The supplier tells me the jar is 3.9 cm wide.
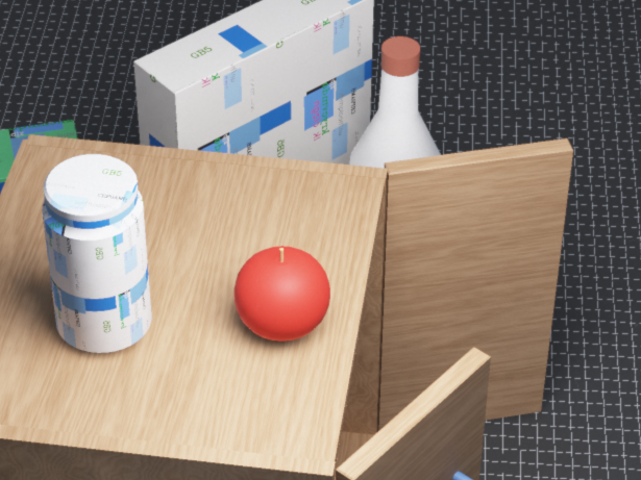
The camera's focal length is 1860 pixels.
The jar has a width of 3.9 cm.
